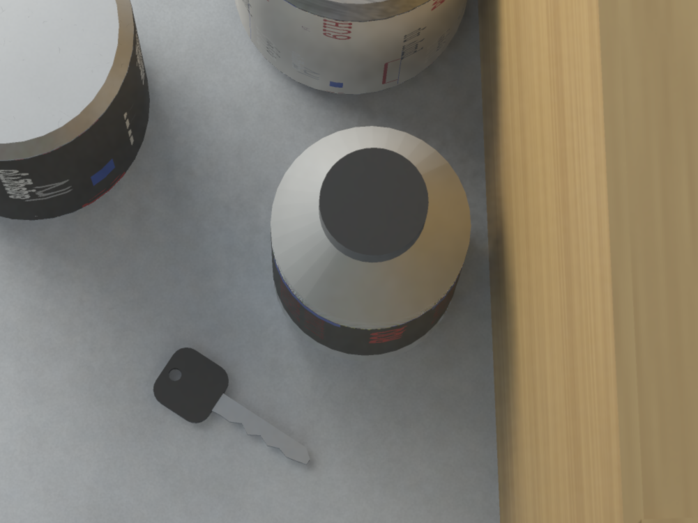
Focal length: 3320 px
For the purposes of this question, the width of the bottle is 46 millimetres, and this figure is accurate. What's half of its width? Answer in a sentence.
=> Going by the figure you gave, it's 23 millimetres.
